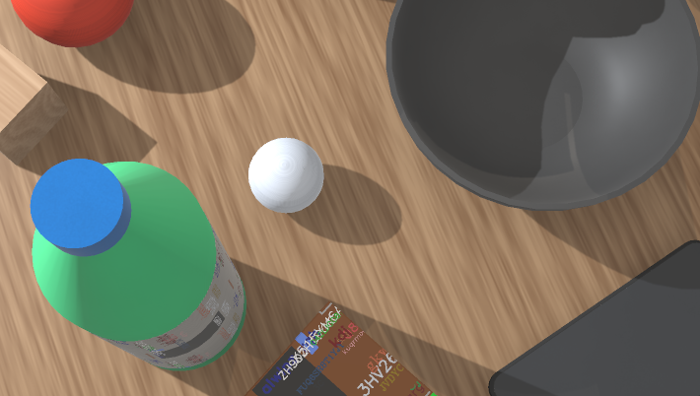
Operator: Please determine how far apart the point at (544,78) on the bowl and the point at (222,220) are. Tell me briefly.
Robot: Around 19.5 cm, point to point.
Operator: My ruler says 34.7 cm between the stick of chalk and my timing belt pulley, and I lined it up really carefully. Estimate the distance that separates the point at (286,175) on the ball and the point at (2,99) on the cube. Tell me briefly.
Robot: ~15.2 cm
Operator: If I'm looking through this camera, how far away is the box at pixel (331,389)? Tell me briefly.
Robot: Approximately 50 cm.
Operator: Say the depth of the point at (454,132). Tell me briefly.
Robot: About 55.3 cm.
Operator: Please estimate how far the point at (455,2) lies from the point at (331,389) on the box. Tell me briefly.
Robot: Close to 22 cm.
